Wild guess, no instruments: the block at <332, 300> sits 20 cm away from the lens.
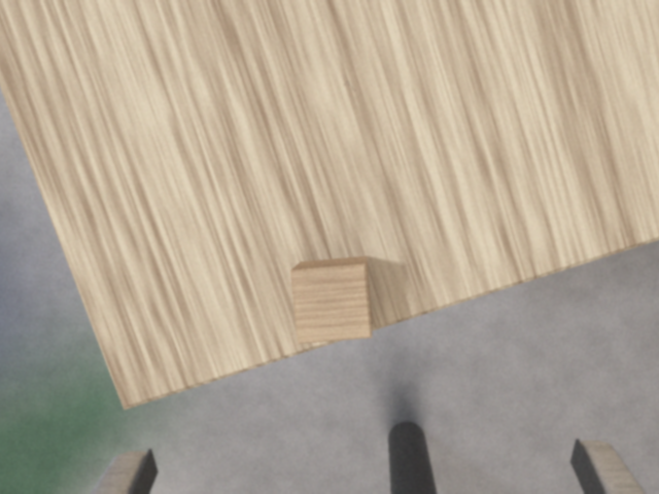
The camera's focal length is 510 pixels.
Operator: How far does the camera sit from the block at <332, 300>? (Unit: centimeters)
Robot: 19.9
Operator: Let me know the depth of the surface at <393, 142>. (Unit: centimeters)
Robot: 22
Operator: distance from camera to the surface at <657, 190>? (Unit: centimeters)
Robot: 21.2
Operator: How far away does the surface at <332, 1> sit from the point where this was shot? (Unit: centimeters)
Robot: 21.7
